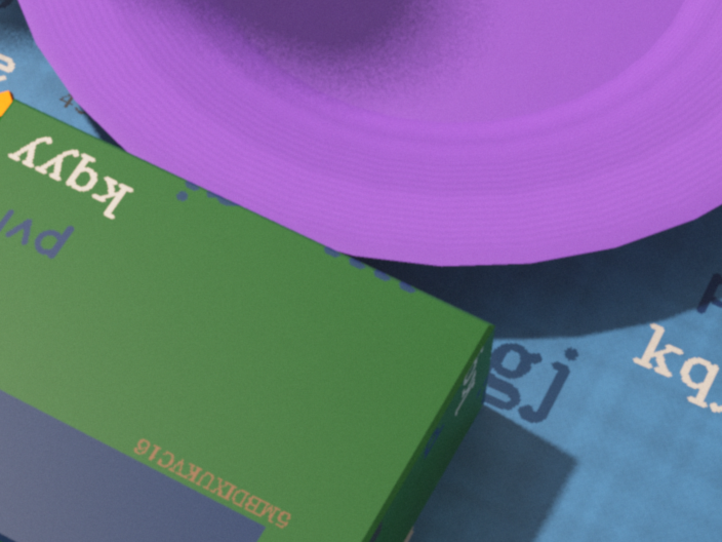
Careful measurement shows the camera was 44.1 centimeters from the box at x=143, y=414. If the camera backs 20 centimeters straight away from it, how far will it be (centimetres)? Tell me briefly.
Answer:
It works out to 64.1 centimeters.
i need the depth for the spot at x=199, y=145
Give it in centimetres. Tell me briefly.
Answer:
The depth is 49.9 centimeters.
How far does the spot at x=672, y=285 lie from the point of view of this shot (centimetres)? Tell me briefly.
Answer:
50.3 centimeters from the camera.
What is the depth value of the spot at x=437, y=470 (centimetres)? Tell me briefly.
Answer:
46.7 centimeters from the camera.
